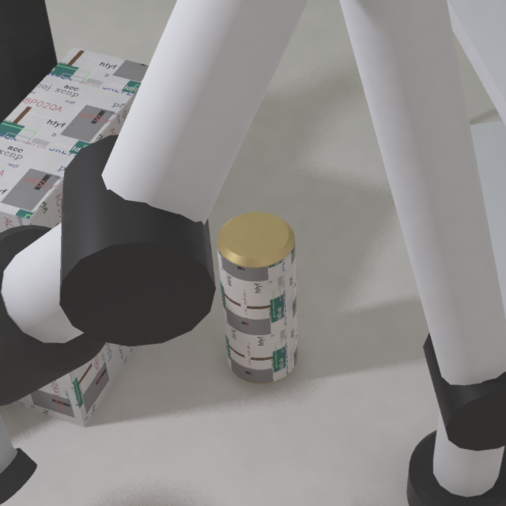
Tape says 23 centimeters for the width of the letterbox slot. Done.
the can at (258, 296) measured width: 5.1 centimeters
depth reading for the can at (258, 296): 74.6 centimeters
